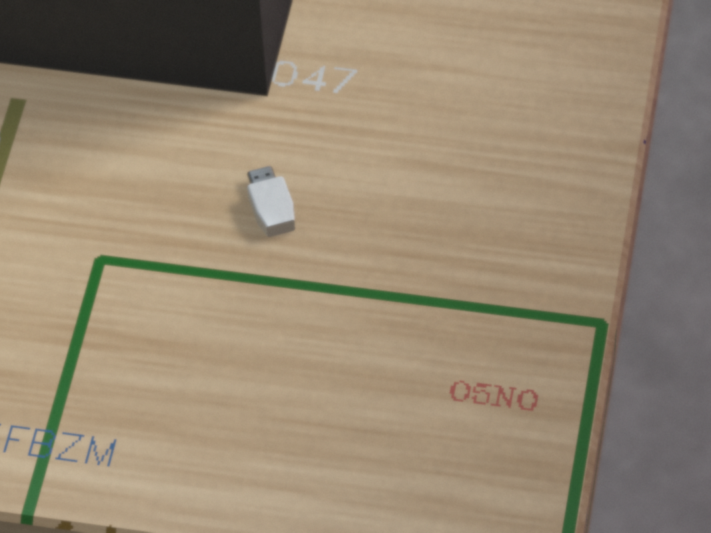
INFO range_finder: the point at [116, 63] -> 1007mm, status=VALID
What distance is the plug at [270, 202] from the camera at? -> roughly 971mm
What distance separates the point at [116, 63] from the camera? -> 1007mm
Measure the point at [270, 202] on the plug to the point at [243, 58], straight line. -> roughly 52mm
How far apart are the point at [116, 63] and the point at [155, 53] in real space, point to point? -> roughly 15mm
